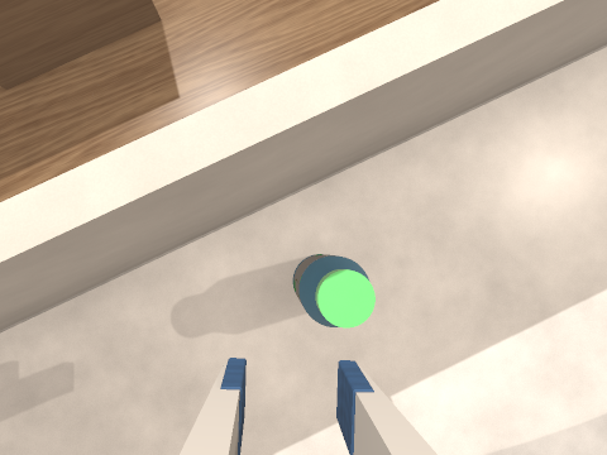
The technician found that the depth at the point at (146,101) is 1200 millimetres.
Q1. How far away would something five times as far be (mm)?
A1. 6000

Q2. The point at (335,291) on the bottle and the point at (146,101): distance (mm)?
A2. 1084

